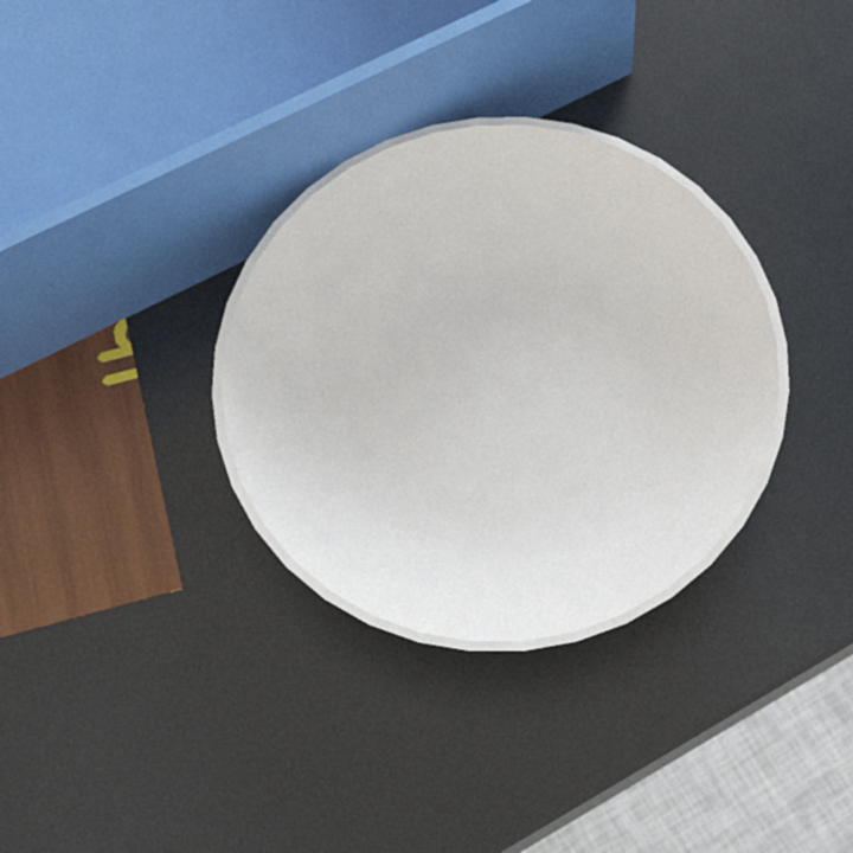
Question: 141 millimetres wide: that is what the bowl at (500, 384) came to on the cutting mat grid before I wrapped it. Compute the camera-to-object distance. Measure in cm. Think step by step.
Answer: True size ≈ 14.1 cm (given)
Edges: (213, 383), (788, 383)
Size in pixels = 788 − 213 = 575 px
Focal length ≈ 1790 px
Distance from the camera = focal length × true size ÷ size in pixels = 1790 × 14.1 ÷ 575 = 43.9 cm
